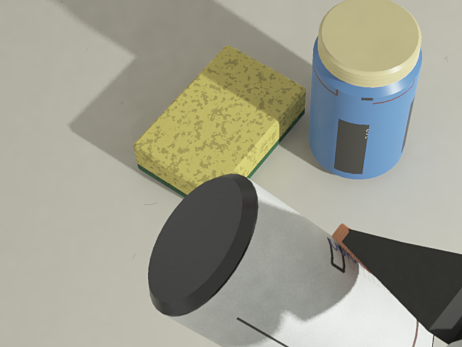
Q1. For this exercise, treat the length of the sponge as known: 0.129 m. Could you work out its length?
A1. 0.129 m

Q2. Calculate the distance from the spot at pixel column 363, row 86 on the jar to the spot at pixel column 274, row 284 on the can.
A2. 0.267 m

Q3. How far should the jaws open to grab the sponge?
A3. 0.087 m

